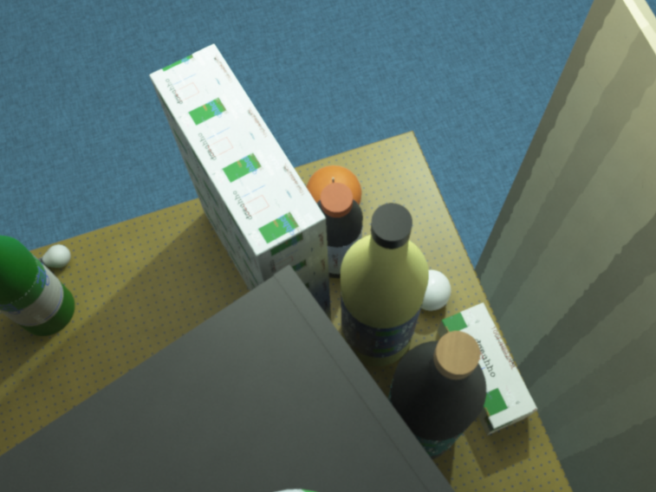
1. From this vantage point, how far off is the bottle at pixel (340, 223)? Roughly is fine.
76 centimeters
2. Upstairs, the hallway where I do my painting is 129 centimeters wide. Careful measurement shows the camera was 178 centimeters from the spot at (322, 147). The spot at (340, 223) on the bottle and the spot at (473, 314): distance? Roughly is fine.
17 centimeters
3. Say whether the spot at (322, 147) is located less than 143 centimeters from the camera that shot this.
nope
